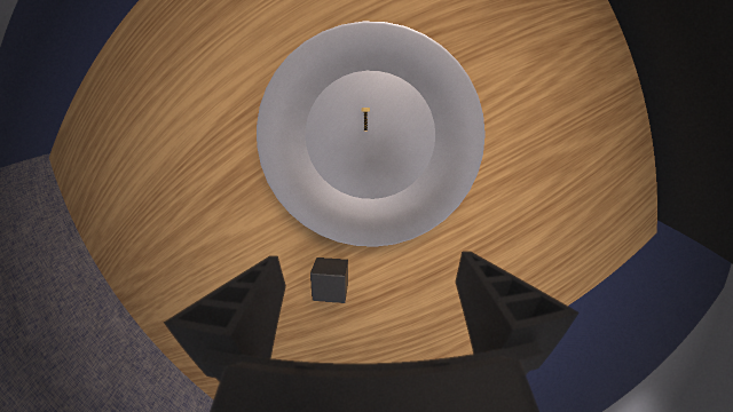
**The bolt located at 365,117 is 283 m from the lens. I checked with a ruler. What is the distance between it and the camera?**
It looks closer to 283 millimetres, so I'd double-check that 283 m.

